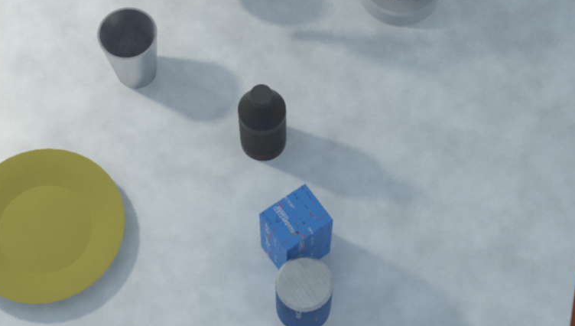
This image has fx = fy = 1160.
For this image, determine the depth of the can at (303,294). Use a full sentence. Relative to the camera, the can at (303,294) sits at a depth of 1.46 m.
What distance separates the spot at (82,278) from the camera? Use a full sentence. In camera coordinates, the spot at (82,278) has a depth of 1.57 m.
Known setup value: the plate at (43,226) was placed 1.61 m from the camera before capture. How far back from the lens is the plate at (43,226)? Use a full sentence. The scene depth at the plate at (43,226) is 1.61 m.
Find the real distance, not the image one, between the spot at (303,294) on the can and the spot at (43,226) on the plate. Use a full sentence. Between the spot at (303,294) on the can and the spot at (43,226) on the plate, the distance is 0.4 m.
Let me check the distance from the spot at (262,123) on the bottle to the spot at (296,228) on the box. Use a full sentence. The 3D distance between the spot at (262,123) on the bottle and the spot at (296,228) on the box comes to 0.16 m.
